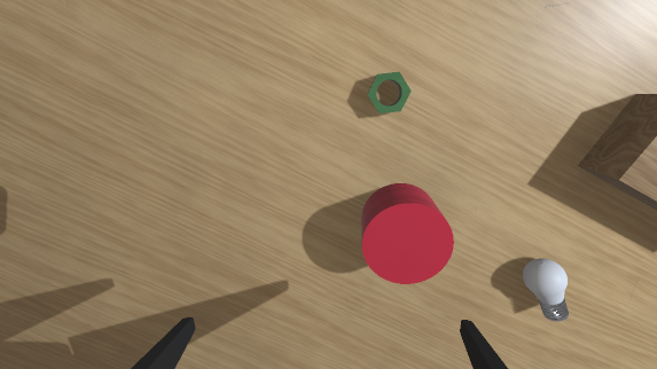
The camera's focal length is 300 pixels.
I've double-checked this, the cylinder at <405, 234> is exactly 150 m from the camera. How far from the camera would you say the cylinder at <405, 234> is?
I think there's been a mix-up: it looks like 149 millimetres, not 150 m.
